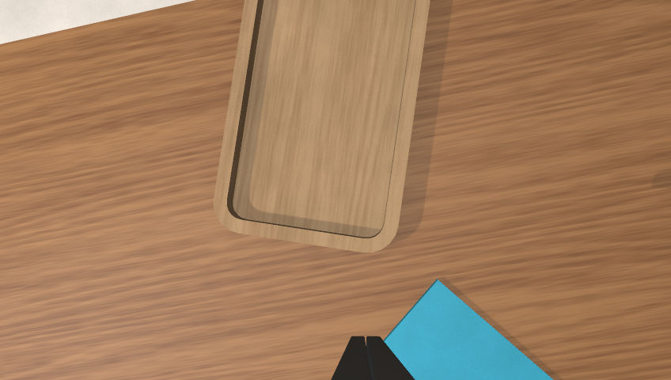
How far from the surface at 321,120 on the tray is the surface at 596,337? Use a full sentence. The straight-line distance between the surface at 321,120 on the tray and the surface at 596,337 is 0.193 meters.
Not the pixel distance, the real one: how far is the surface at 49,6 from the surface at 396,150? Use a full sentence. The segment joining the surface at 49,6 and the surface at 396,150 has a length of 0.236 meters.
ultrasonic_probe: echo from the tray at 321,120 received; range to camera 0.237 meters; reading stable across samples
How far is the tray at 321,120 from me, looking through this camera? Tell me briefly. The depth of the tray at 321,120 is 0.237 meters.
